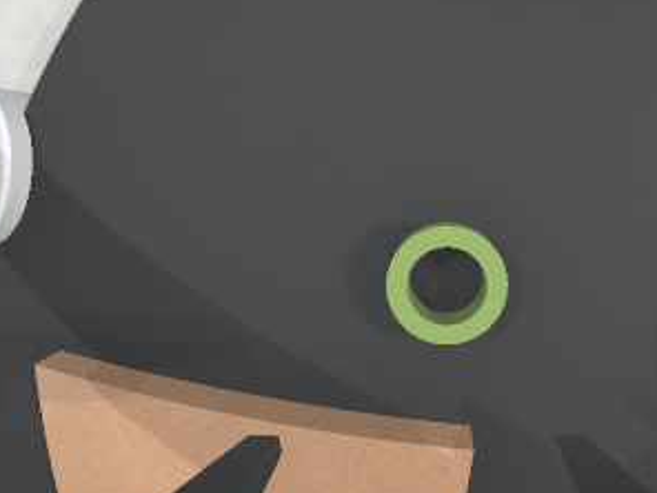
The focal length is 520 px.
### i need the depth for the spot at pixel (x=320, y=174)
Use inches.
8.8 inches

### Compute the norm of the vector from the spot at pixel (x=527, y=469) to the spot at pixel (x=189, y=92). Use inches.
9.5 inches

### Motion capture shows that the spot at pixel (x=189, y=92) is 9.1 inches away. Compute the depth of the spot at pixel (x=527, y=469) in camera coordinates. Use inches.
8.8 inches

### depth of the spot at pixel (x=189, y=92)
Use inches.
9.1 inches

